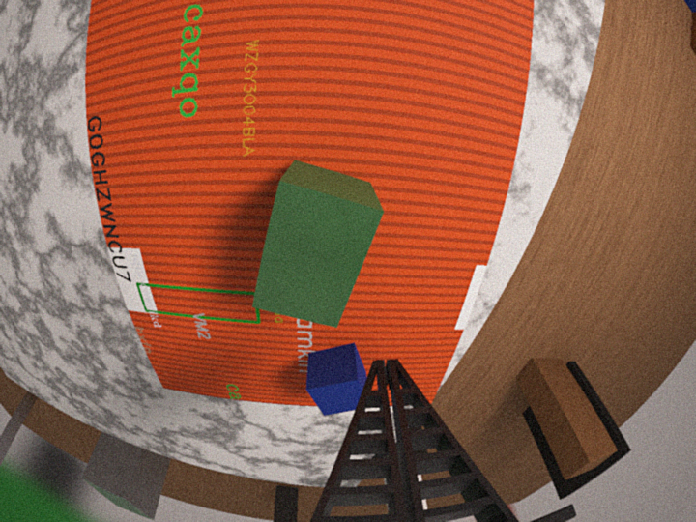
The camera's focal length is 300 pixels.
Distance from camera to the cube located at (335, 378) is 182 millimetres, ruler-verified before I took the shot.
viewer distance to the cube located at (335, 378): 182 millimetres
